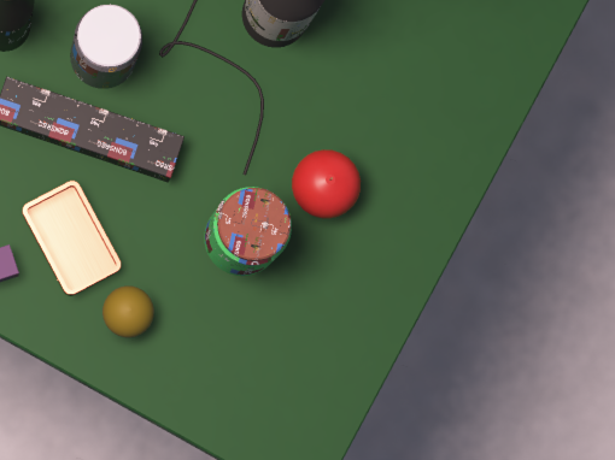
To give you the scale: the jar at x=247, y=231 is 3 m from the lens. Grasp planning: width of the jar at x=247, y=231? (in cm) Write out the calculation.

Depth = 300.0 cm (your figure)
Endpoints: (219, 203), (274, 258)
Span in pixels = √((274 − 219)² + (258 − 203)²) = 78 px
Focal length ≈ 2830 px
True span = depth × span in pixels / focal length = 300.0 × 78 / 2830 = 8.3 cm
